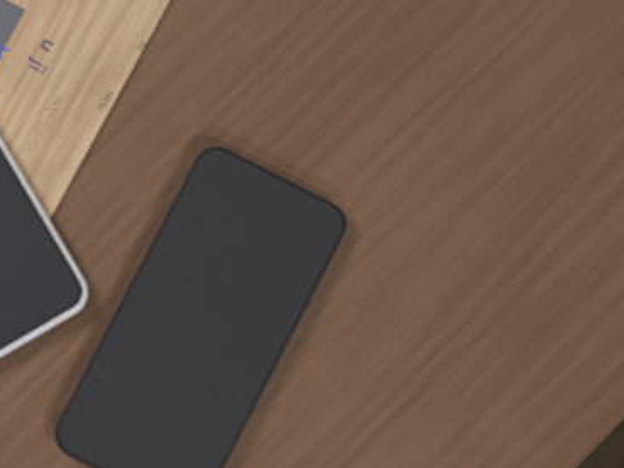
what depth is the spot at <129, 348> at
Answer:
Roughly 5.1 feet
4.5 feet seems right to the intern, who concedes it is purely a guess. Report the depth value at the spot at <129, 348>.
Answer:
Roughly 5.1 feet
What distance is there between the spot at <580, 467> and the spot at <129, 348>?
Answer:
Roughly 2.6 feet
